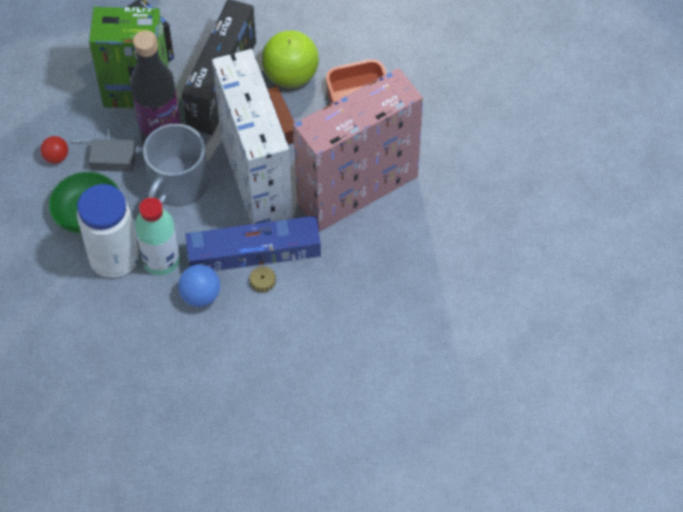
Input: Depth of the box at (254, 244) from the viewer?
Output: 7.7 ft.
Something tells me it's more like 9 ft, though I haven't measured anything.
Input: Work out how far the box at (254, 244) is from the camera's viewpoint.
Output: 7.7 ft.
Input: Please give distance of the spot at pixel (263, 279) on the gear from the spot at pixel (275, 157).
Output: 0.6 ft.
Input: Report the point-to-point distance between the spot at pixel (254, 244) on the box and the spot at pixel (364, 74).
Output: 1.1 ft.
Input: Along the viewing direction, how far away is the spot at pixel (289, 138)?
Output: 8.1 ft.
